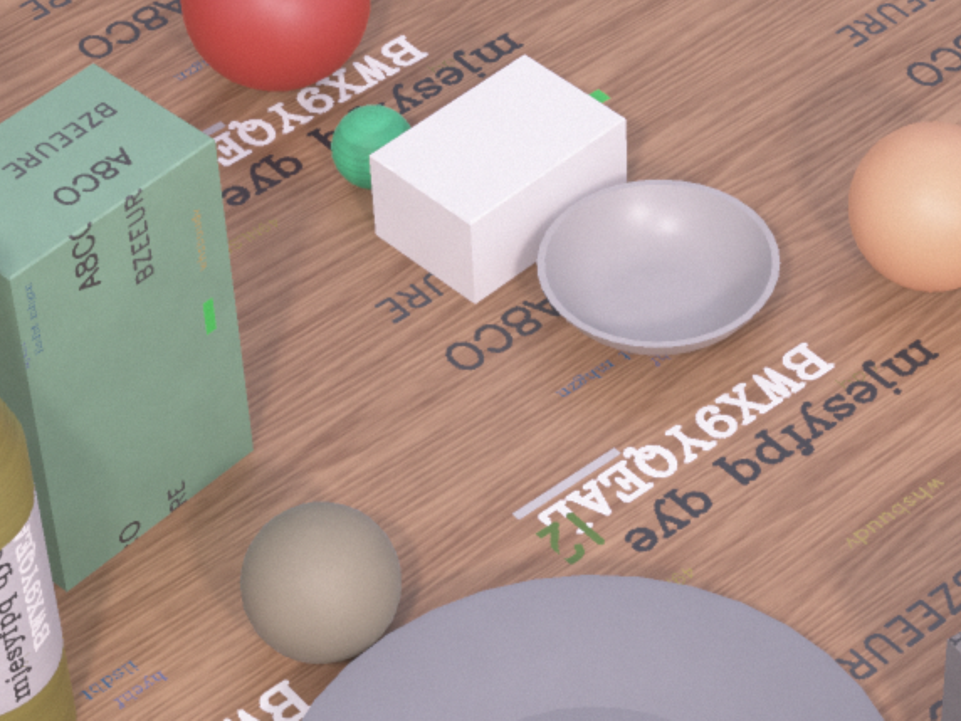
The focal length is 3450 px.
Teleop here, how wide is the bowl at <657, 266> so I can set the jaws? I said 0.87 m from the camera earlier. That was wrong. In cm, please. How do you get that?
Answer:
Depth: about 134.9 cm
Edges: (538, 268), (778, 268)
Span in pixels = 778 - 538 = 240 px
Physical span = depth * span in pixels / focal length = 134.9 * 240 / 3450 = 9.4 cm
